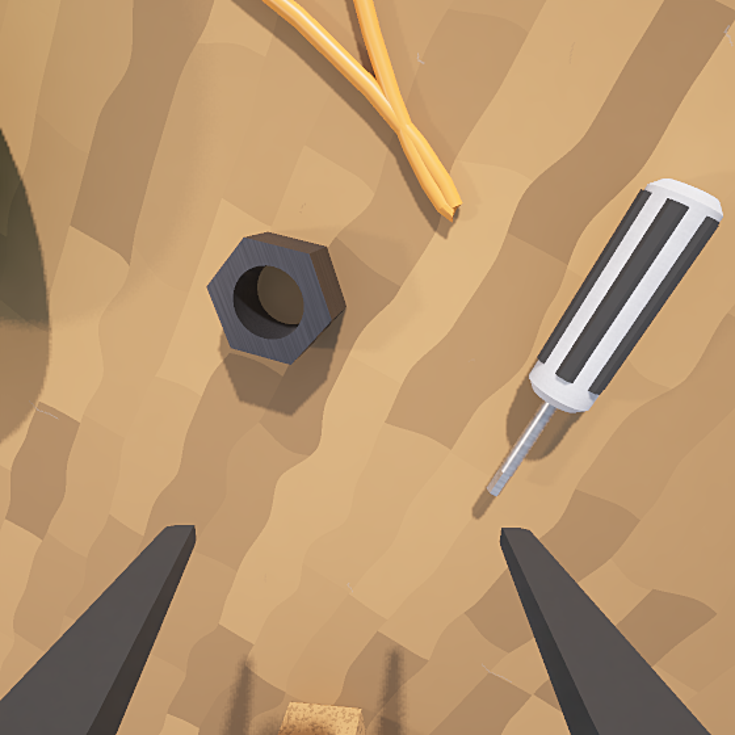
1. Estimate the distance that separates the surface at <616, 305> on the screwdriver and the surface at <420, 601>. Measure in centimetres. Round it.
Measured point to point, the surface at <616, 305> on the screwdriver and the surface at <420, 601> are 15 cm apart.
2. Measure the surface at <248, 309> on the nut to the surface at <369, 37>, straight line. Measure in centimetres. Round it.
The straight-line distance between the surface at <248, 309> on the nut and the surface at <369, 37> is 9 cm.
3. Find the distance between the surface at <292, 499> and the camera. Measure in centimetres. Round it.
The camera sees the surface at <292, 499> at a depth of 22 cm.
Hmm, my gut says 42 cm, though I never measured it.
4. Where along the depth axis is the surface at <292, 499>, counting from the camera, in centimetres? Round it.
The surface at <292, 499> is at a depth of 22 cm.
